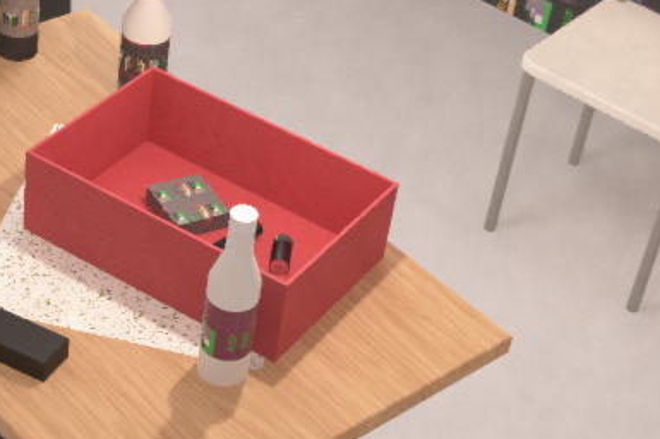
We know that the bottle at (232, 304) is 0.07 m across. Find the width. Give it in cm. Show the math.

True span = 7.0 cm (from the question)
So the width is 7.0 cm.
